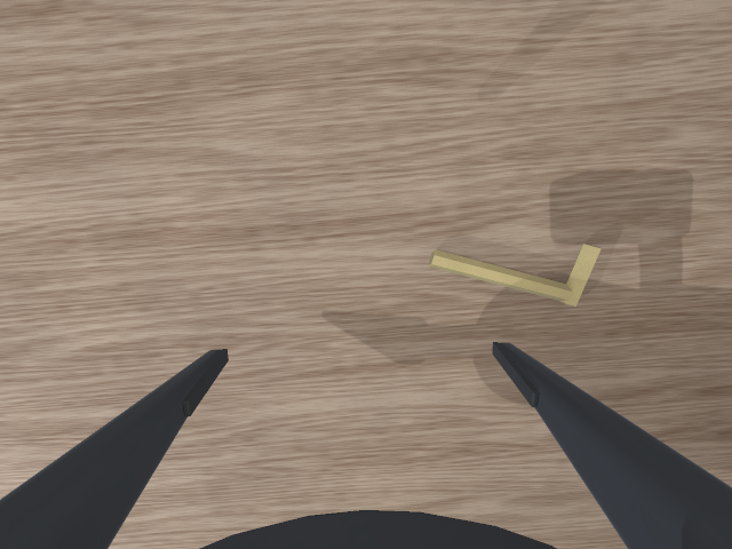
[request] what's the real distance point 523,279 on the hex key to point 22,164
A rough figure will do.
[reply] 23 centimeters
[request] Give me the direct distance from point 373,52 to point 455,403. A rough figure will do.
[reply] 17 centimeters
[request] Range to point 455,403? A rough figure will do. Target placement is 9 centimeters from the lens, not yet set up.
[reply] 20 centimeters
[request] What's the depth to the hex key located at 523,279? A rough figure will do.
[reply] 17 centimeters
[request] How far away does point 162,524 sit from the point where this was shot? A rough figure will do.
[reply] 22 centimeters
